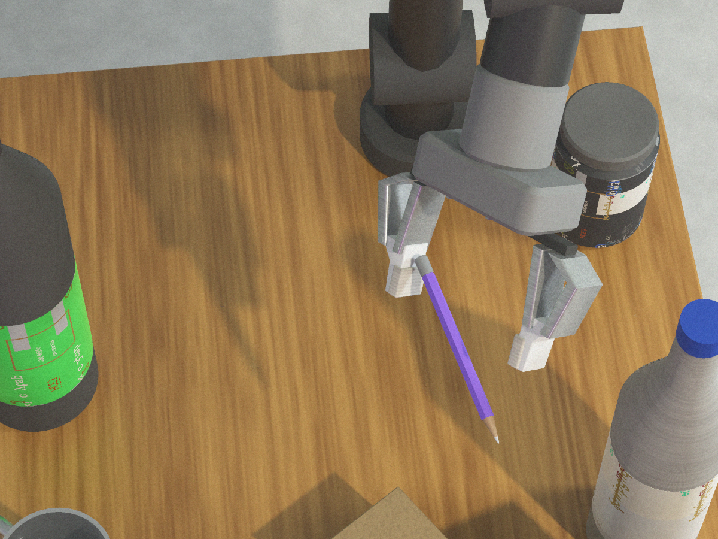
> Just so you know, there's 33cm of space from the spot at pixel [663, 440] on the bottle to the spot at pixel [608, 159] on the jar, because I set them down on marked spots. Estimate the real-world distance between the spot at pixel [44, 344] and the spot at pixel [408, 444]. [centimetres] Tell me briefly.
33cm
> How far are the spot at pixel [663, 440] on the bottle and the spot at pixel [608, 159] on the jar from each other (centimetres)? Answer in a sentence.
I get 33cm.
